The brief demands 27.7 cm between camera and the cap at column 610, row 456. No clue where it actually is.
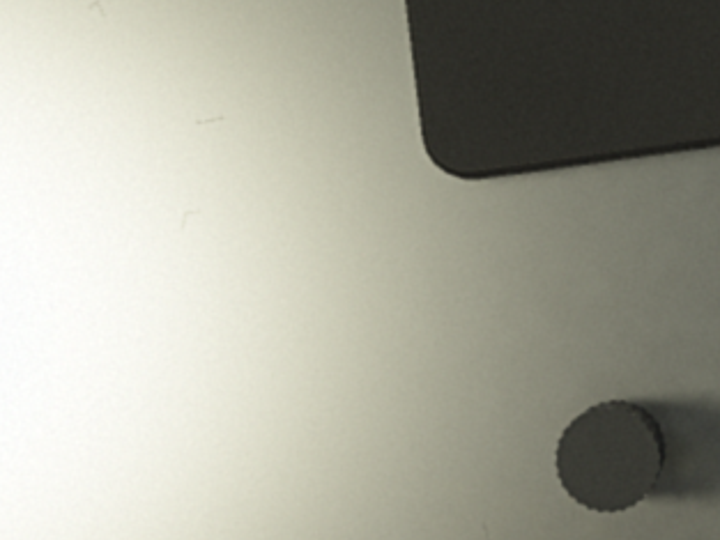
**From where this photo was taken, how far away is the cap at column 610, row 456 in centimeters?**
30.6 cm.

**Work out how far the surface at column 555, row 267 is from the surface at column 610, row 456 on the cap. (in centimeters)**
~4.9 cm

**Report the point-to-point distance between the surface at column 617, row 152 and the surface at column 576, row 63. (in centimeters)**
My estimate is 2.2 cm.

